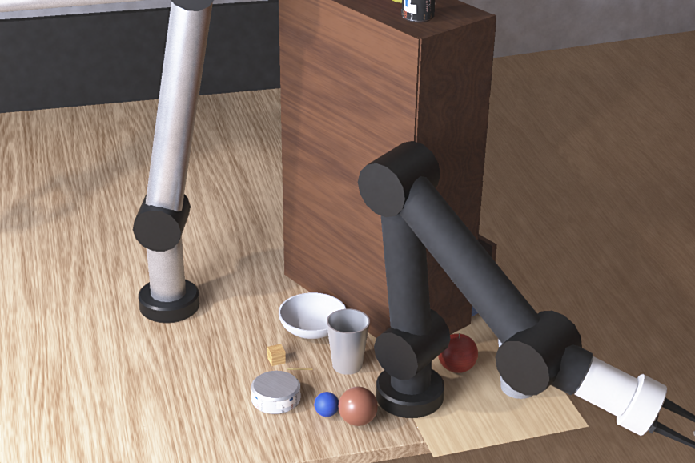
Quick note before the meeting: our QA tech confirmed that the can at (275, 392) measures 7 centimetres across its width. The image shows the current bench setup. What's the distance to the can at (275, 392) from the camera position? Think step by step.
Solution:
Real size = 7.0 cm, as given
Endpoints: (251, 392), (299, 392)
Size in pixels = 299 - 251 = 48 px
Focal length ≈ 1220 px
Distance from the camera = focal length × real size / size in pixels = 1220 × 7.0 / 48 = 177.9 cm
